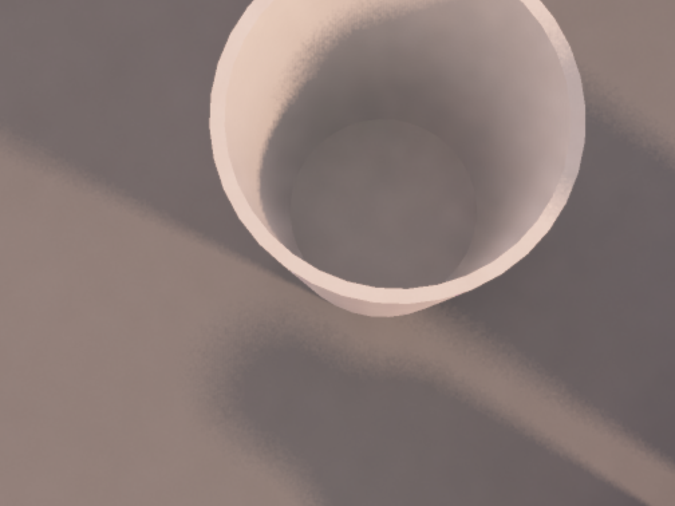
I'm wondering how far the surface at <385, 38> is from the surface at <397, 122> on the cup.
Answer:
roughly 5.4 centimetres
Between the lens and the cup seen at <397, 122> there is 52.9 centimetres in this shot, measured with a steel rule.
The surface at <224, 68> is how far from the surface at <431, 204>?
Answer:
roughly 11.8 centimetres
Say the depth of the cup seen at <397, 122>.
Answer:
52.9 centimetres
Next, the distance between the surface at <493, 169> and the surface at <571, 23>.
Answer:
roughly 6.1 centimetres
